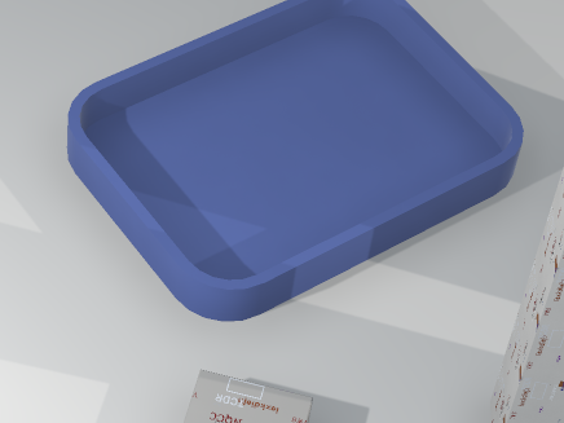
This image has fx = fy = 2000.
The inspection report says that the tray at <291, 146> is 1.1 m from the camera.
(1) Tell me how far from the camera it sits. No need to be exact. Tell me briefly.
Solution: 1.1 m from the camera.
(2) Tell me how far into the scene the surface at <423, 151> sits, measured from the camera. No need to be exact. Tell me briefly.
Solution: 1.1 m.
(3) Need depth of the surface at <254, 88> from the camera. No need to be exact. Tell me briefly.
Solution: 1.1 m.
